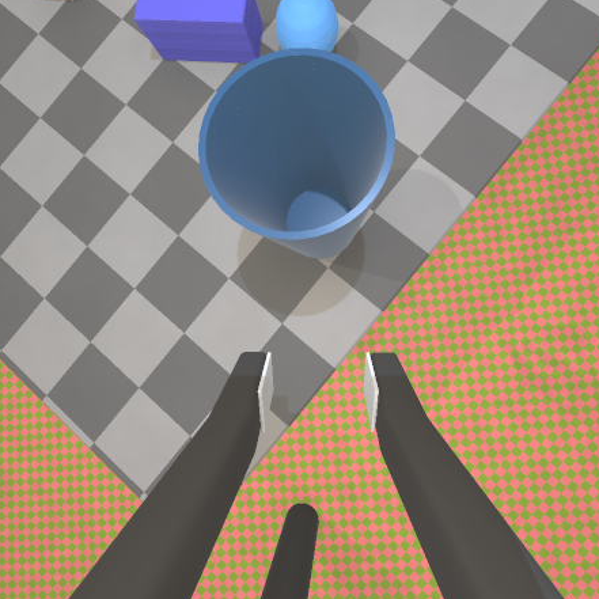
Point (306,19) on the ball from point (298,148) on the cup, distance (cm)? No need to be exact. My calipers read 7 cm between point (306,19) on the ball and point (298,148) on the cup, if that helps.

The answer is 7 cm.

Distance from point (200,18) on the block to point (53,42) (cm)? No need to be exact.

It comes to 12 cm.

